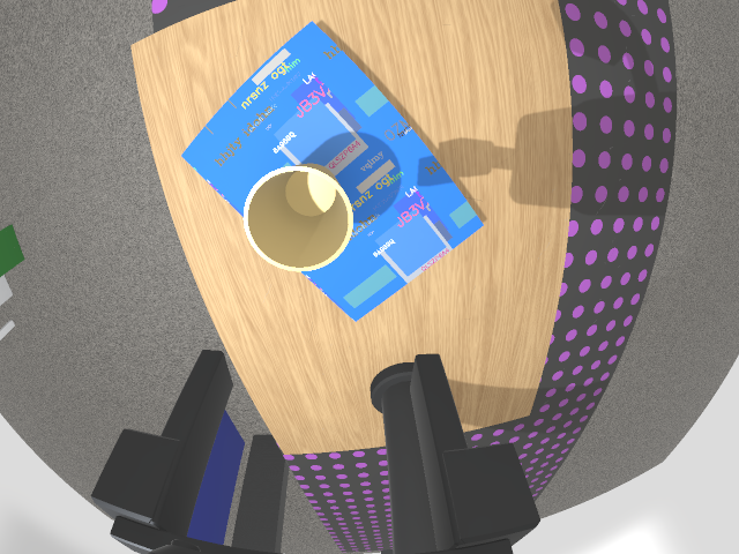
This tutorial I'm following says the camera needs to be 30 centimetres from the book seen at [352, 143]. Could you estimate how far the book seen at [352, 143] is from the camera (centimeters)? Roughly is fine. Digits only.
26
